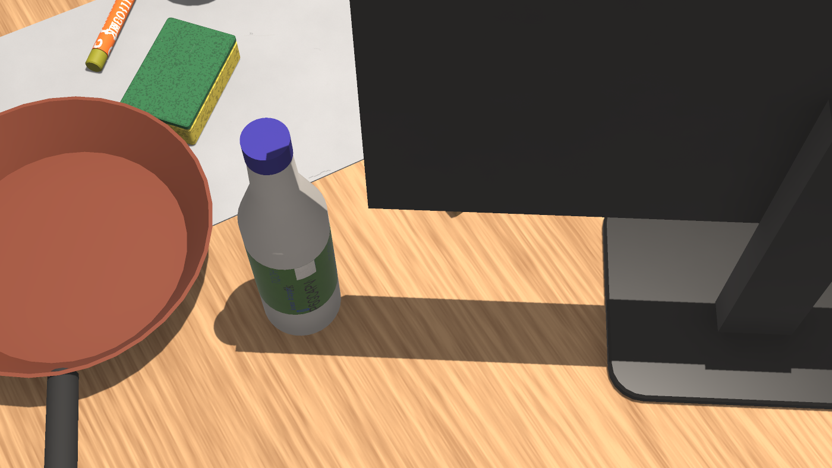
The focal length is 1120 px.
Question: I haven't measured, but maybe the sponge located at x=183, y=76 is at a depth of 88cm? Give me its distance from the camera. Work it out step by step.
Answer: Real size ≈ 6.9 cm
Edge pixels: (147, 54), (220, 95)
Size in the image = √((220 - 147)² + (95 - 54)²) = 84 px
Distance from the camera = focal length · real size / size in the image = 1120 · 6.9 / 84 = 92.0 cm
